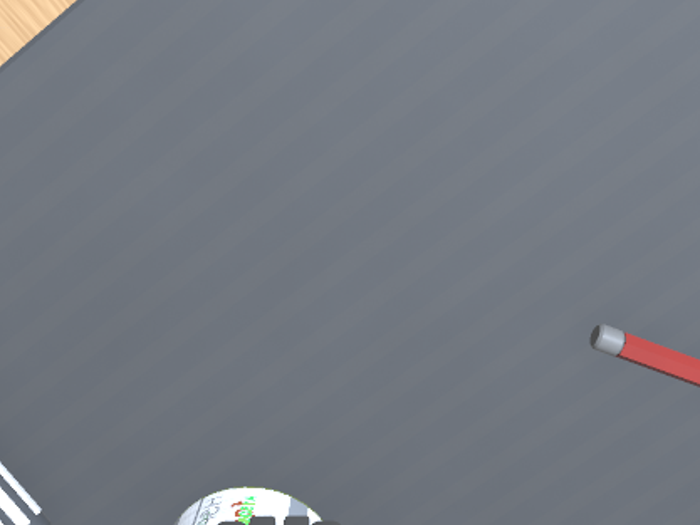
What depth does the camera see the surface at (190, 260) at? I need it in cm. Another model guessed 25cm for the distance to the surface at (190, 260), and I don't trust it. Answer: Looks like 30.2cm.
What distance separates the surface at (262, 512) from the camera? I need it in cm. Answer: Close to 30.8cm.
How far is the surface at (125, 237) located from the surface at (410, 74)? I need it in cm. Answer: Just about 11.1cm.
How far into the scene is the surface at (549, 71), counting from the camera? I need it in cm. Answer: Looks like 27.8cm.
